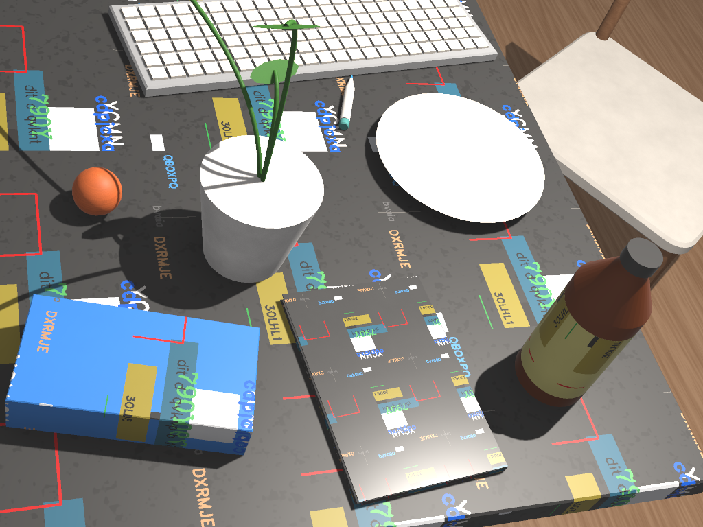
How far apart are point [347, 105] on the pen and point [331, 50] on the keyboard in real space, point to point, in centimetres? 8.3 cm
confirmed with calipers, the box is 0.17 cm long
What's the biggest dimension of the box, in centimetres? Roughly 17.8 cm. The 0.17 cm figure must have the wrong number or unit.
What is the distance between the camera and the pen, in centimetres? 101.9 cm
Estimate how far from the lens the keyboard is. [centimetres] 106.3 cm
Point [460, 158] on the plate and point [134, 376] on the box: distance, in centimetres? 45.8 cm
